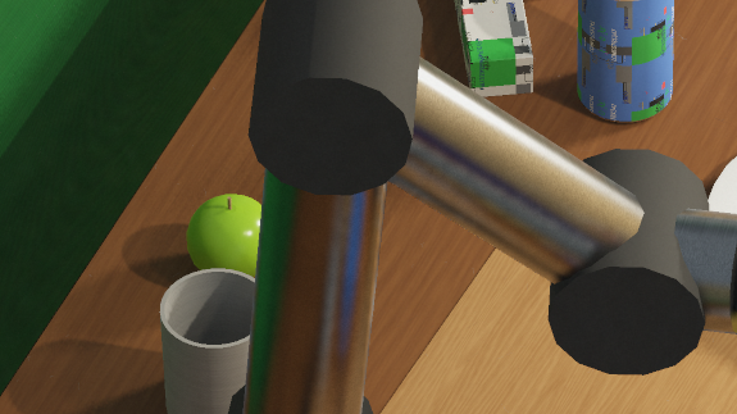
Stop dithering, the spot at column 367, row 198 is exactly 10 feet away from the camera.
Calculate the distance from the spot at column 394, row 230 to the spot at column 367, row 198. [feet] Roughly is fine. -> 2 feet.
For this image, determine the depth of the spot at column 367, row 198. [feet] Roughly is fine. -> 10 feet.
